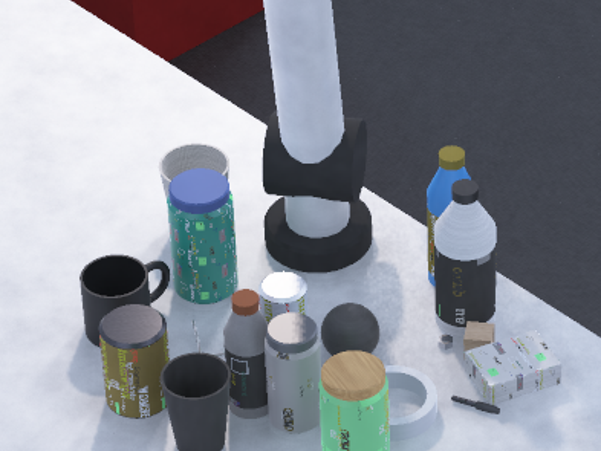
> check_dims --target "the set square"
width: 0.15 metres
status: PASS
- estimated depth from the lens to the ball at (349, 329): 3.33 metres
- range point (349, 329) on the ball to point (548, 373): 0.23 metres
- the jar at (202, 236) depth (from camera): 3.39 metres
